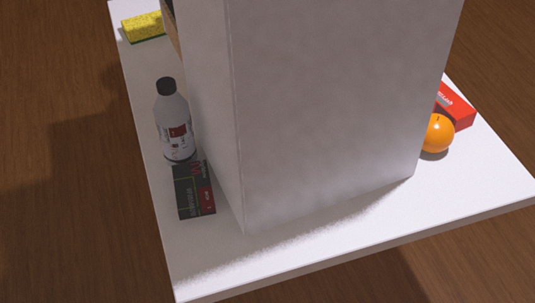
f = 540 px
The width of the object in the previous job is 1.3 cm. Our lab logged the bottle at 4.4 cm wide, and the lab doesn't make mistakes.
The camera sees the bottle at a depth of 67.2 cm.
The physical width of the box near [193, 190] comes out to 4.5 cm.
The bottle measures 4.4 cm across.
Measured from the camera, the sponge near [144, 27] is 92.1 cm away.
